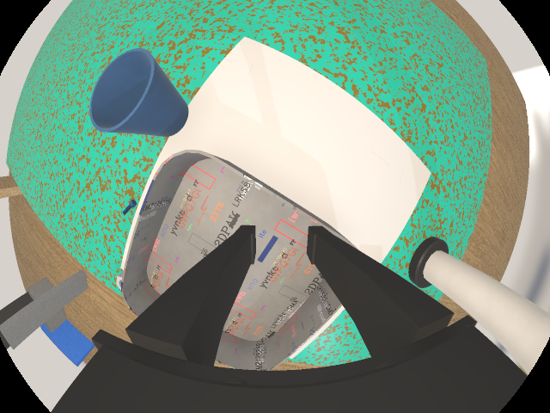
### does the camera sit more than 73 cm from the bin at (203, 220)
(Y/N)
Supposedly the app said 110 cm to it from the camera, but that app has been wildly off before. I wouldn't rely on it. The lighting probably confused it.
N

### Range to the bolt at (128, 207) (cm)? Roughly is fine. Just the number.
21

